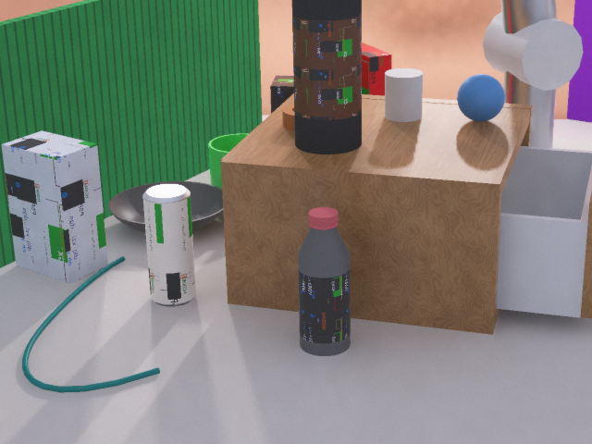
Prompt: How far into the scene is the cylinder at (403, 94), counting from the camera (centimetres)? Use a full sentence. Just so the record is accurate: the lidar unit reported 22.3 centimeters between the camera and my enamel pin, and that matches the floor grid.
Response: The cylinder at (403, 94) has a depth from the camera of 138.6 centimeters.

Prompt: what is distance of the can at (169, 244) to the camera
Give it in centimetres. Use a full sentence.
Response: The camera is separated from the can at (169, 244) by 130.2 centimeters.

